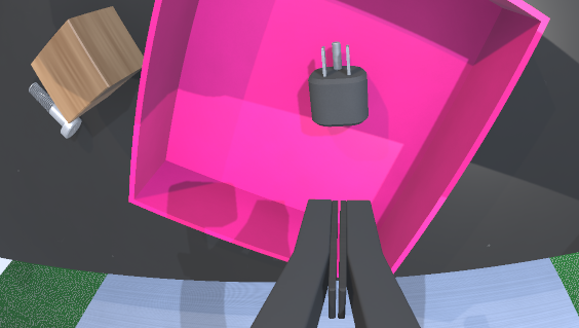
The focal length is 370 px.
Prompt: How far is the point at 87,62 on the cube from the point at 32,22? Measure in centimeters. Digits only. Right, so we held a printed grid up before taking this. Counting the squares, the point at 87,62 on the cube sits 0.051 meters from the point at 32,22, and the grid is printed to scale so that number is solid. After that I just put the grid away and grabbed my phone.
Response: 5.1

